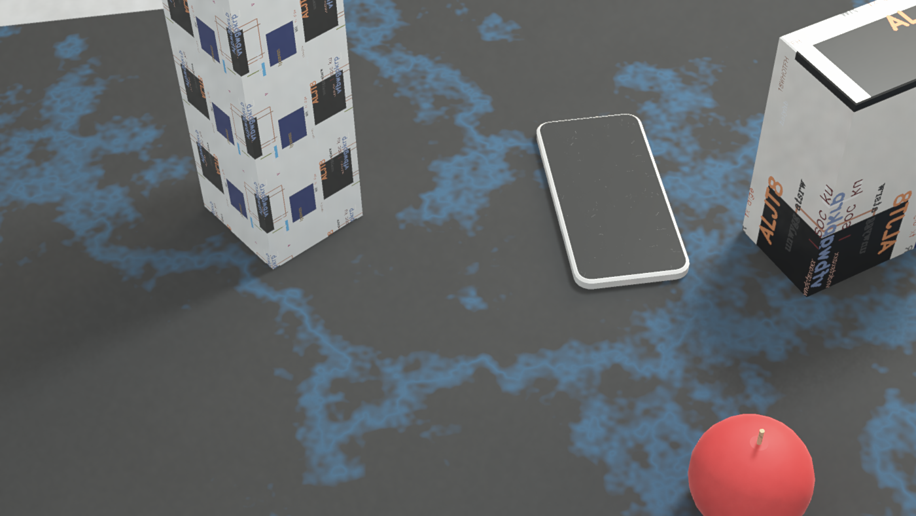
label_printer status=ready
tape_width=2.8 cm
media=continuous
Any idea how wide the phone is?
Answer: roughly 7.2 cm
